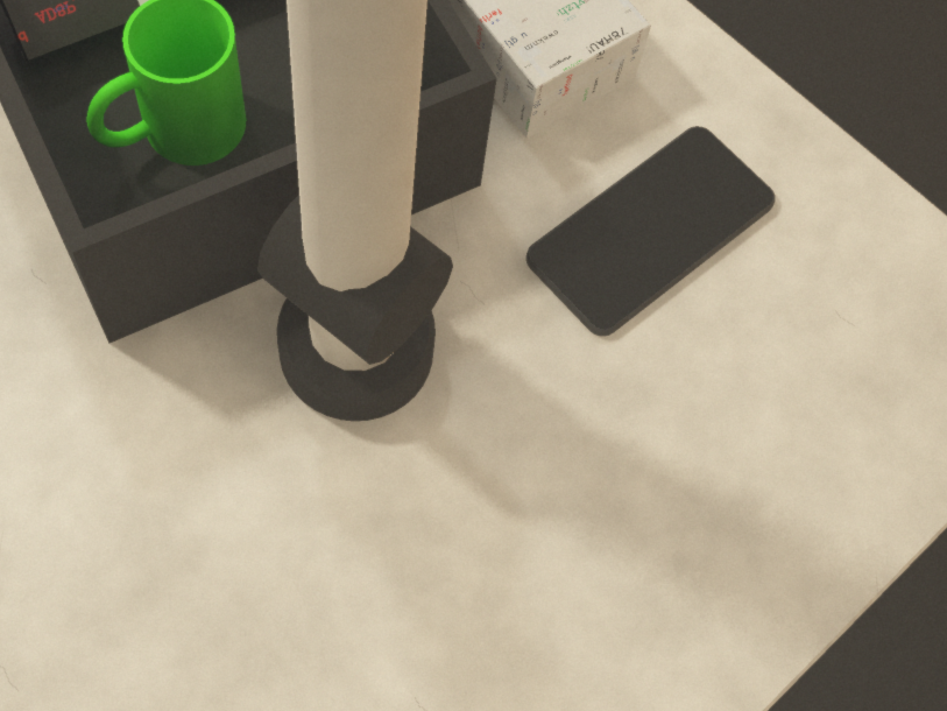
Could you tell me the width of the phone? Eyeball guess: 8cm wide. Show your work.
Distance from the camera ≈ 89.7 cm
Endpoints: (615, 182), (686, 274)
Apparent span = √((686 - 615)² + (274 - 182)²) = 116 px
Focal length ≈ 1400 px
Actual span = distance from the camera · apparent span / focal length = 89.7 · 116 / 1400 = 7.4 cm
